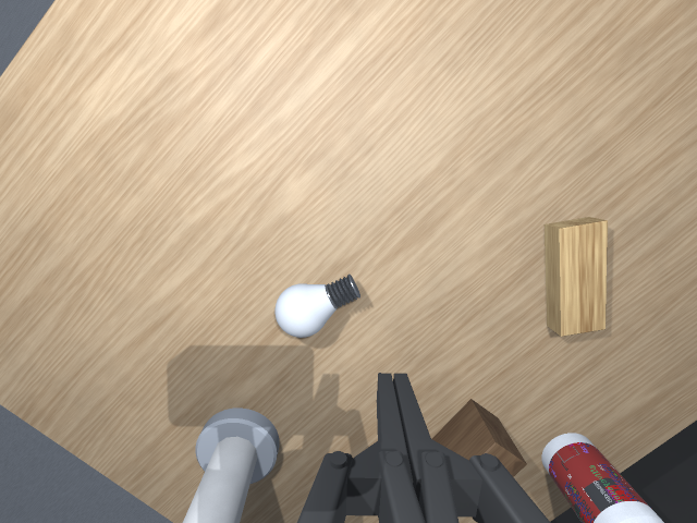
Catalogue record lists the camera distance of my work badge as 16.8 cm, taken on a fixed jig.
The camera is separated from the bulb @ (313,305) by 32.2 cm.
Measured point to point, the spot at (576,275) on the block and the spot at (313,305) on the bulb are 25.1 cm apart.
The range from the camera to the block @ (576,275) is 33.7 cm.
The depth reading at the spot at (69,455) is 127.1 cm.
